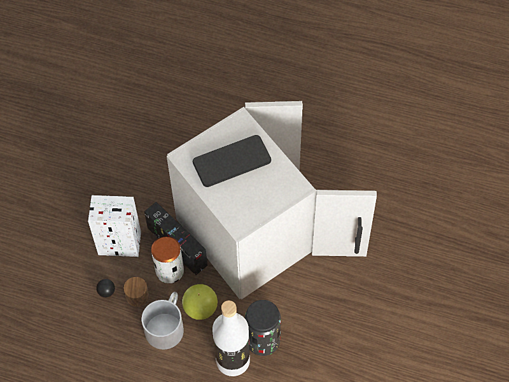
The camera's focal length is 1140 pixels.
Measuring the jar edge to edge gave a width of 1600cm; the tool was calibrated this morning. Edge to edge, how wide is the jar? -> 1600cm can't be right. It looks like about 7cm.
